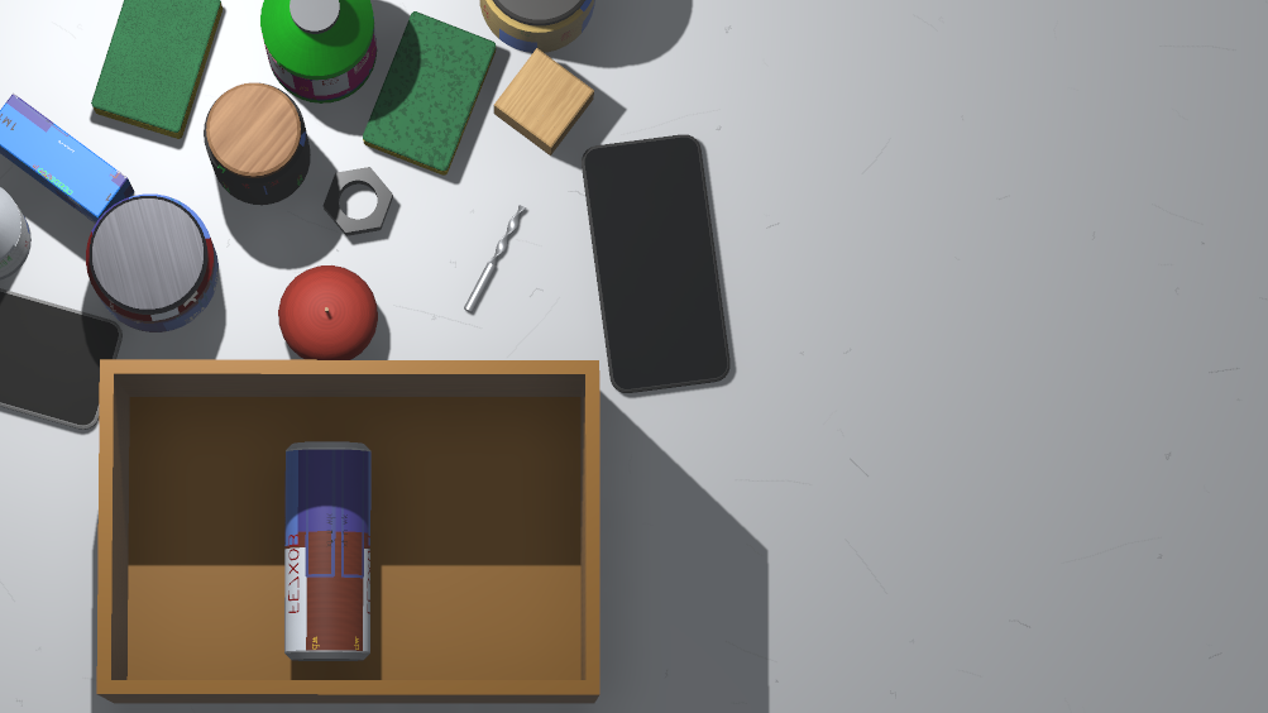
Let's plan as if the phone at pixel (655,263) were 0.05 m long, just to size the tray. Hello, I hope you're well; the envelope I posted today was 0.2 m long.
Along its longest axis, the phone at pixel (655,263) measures 0.16 m.
